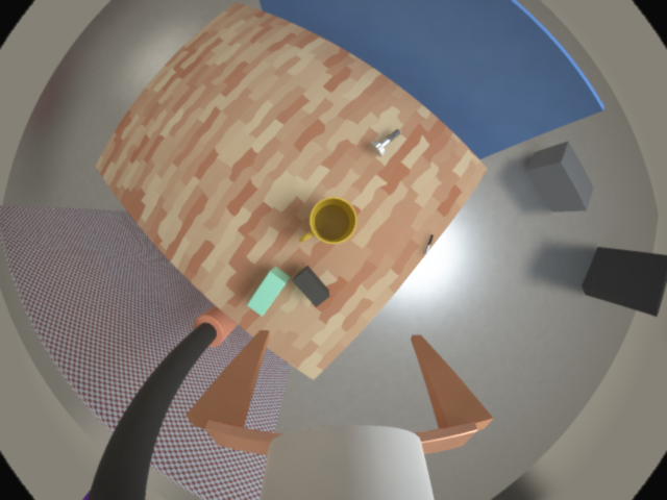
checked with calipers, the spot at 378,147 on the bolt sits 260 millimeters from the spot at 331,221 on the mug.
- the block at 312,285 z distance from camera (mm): 651
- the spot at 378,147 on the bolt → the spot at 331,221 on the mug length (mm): 260
